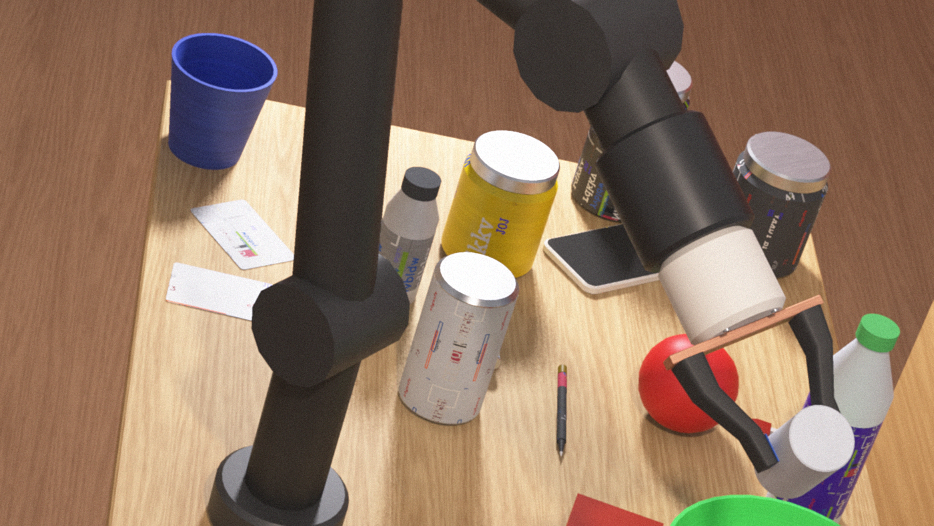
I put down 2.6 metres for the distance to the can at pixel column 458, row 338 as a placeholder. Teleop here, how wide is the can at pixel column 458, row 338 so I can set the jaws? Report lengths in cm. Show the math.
Distance: about 197.4 cm
Opposite edges: (417, 326), (499, 352)
Apparent span = sqrt((499 - 417)^2 + (352 - 326)^2) = 86 px
Focal length: about 2610 px
True span = distance * apparent span / focal length = 197.4 * 86 / 2610 = 6.5 cm
